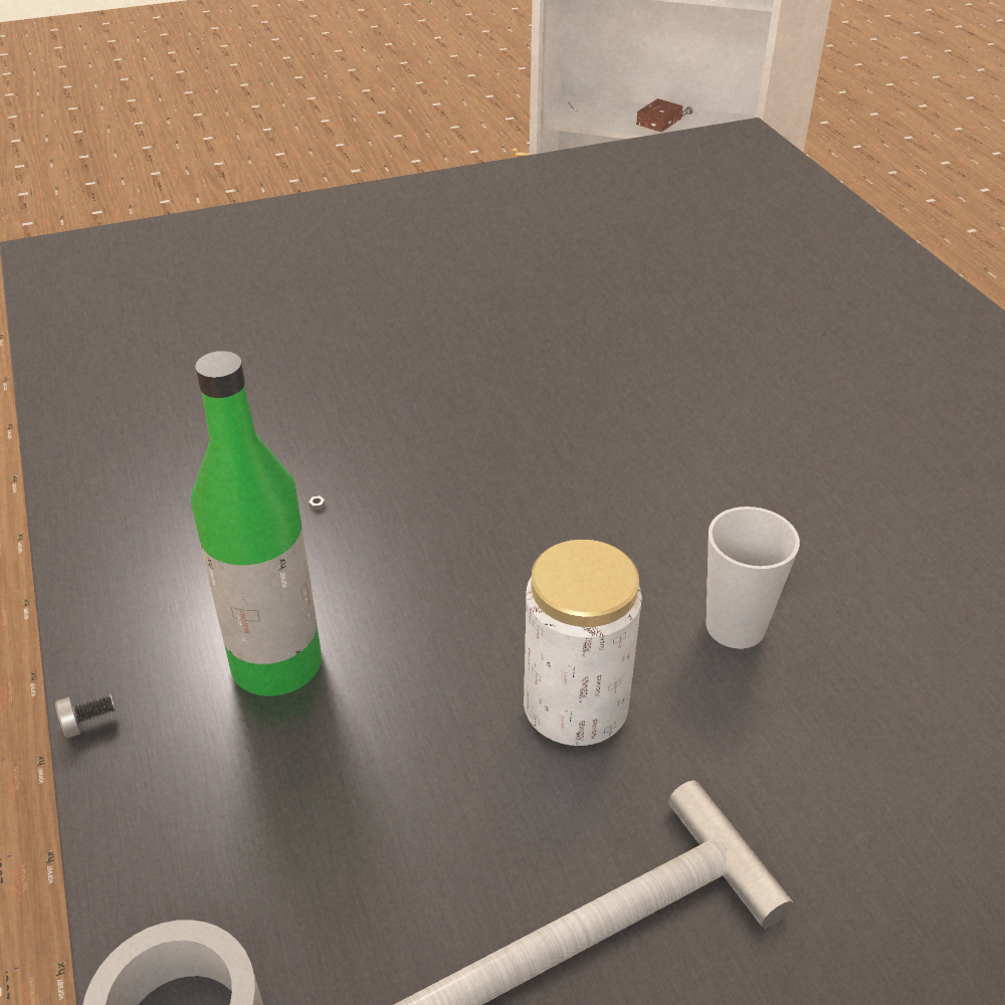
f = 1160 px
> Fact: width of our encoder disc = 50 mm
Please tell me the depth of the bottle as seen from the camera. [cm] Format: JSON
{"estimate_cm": 83.2}
